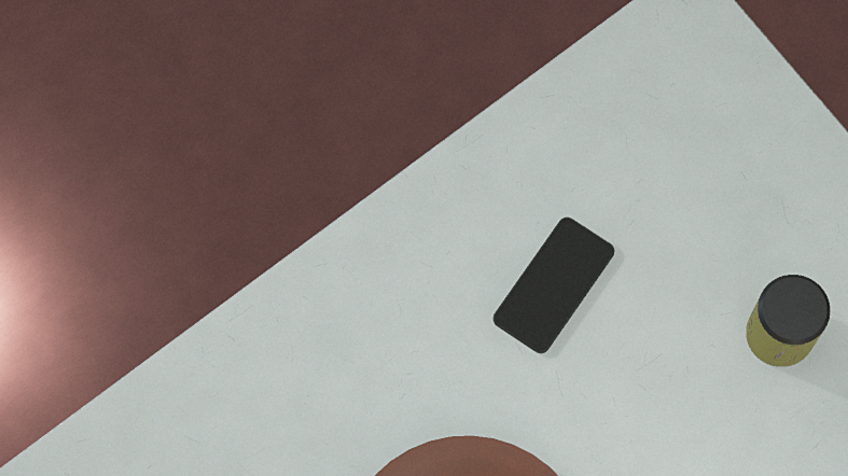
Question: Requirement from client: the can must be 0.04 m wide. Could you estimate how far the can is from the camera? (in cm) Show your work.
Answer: True size ≈ 7.2 cm
Endpoints: (755, 304), (819, 336)
Size in the image = √((819 - 755)² + (336 - 304)²) = 72 px
Focal length ≈ 2000 px
Depth = focal length × true size / size in the image = 2000 × 7.2 / 72 = 200.0 cm
